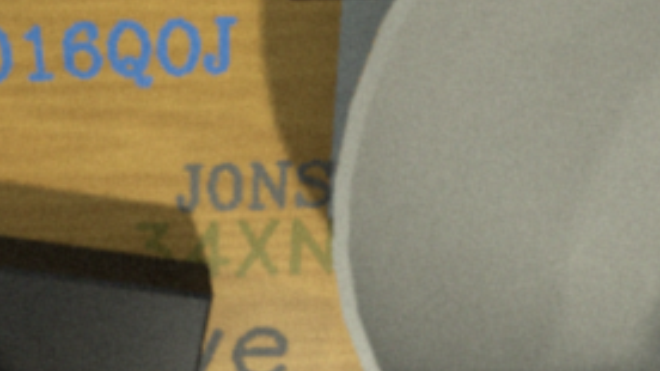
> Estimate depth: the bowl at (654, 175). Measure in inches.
7.4 inches
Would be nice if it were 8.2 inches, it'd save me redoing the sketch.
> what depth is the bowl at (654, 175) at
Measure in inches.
7.4 inches
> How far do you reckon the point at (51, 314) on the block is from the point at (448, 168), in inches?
4 inches
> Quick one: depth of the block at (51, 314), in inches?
5.6 inches
